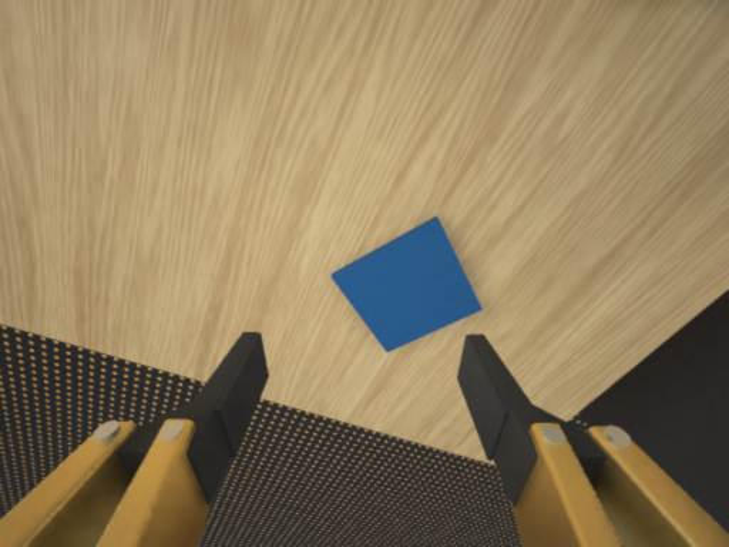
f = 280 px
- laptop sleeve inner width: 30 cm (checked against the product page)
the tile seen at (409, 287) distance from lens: 21.9 cm
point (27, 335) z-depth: 118.3 cm
